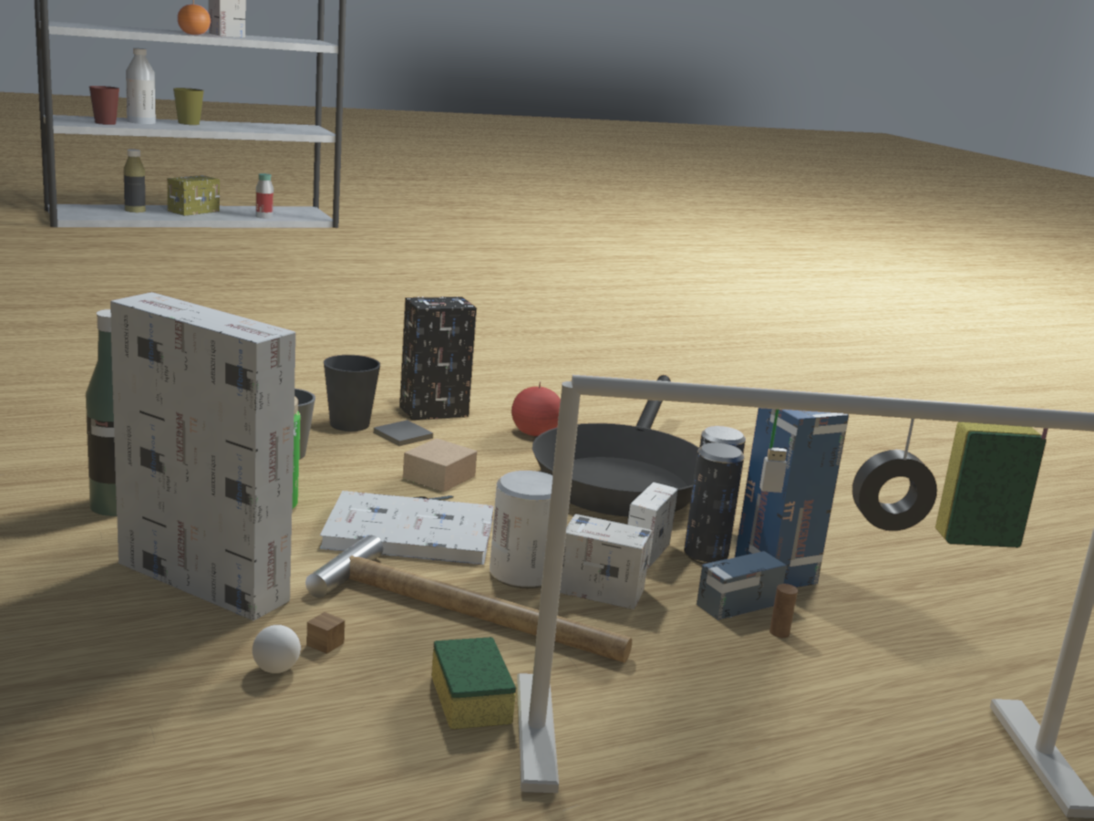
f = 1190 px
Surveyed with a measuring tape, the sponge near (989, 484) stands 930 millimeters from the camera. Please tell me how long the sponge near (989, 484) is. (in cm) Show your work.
Depth = 93.0 cm (as stated)
Edge pixels: (977, 546), (1003, 425)
Apparent size = sqrt((1003 - 977)^2 + (546 - 425)^2) = 124 px
Real size = depth * apparent size / focal length = 93.0 * 124 / 1190 = 9.7 cm
